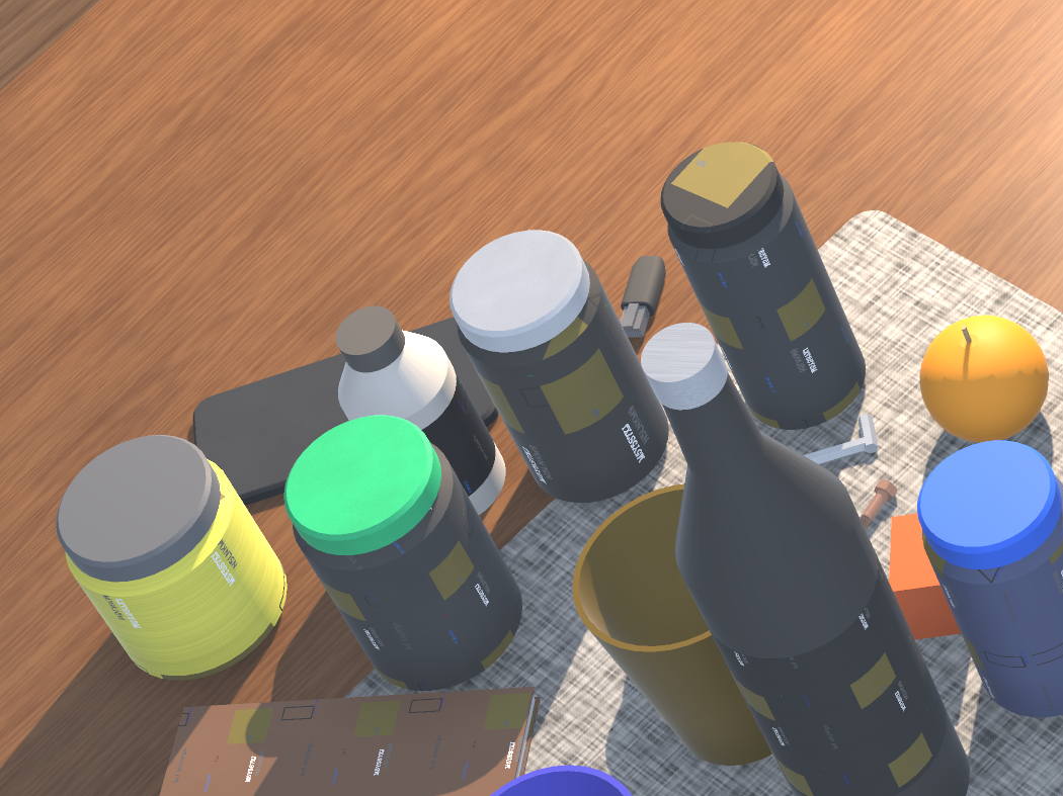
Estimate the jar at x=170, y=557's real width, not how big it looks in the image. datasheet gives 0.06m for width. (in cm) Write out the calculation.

True size ≈ 6.0 cm (as stated)
Answer: 6.0 cm
